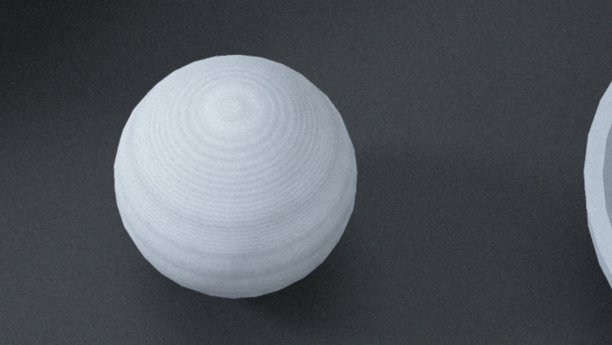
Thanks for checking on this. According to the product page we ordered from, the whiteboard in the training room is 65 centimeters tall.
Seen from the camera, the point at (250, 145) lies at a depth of 30 centimeters.
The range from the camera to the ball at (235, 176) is 30 centimeters.
